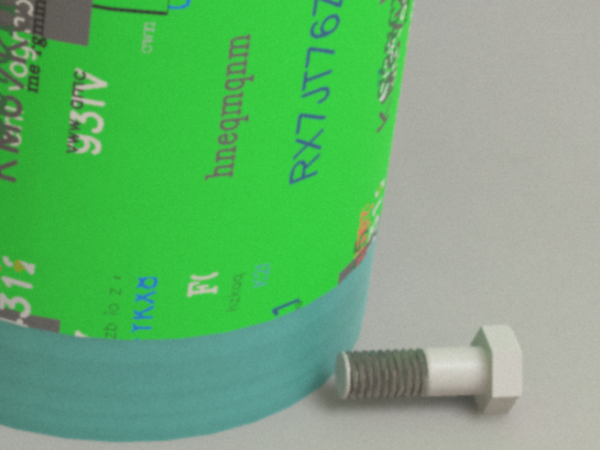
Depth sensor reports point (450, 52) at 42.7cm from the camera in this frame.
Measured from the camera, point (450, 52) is 42.7cm away.
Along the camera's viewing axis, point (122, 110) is 34.2cm out.
